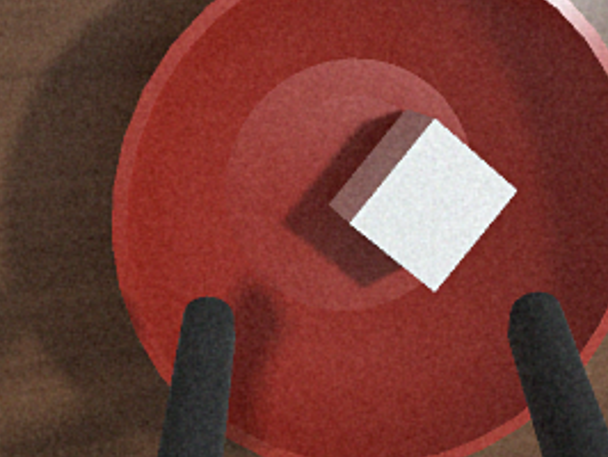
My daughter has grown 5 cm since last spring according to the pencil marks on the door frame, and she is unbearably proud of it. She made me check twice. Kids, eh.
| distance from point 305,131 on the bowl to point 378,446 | 8 cm |
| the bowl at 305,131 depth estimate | 23 cm |
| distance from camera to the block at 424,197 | 22 cm |
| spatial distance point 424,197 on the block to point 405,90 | 3 cm |
